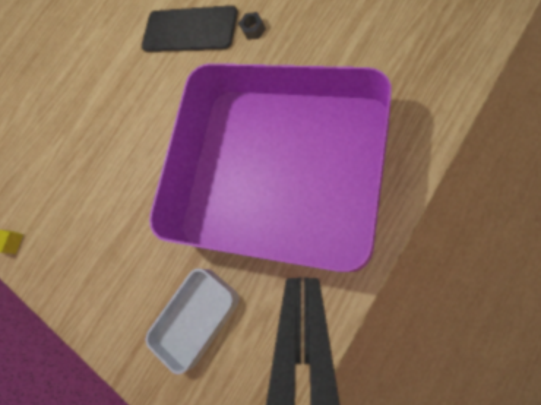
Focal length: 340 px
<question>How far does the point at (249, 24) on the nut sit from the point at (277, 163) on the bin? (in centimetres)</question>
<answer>roughly 22 cm</answer>
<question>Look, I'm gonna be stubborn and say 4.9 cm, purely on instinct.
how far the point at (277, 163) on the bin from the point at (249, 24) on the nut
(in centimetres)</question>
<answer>roughly 22 cm</answer>
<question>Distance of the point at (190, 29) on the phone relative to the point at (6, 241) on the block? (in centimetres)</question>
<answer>roughly 39.7 cm</answer>
